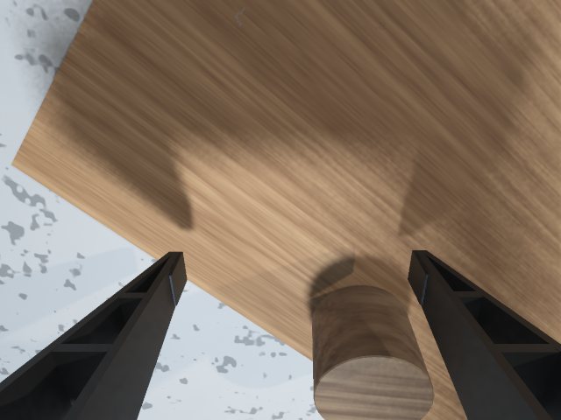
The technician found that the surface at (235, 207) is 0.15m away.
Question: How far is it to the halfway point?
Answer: 0.075m.

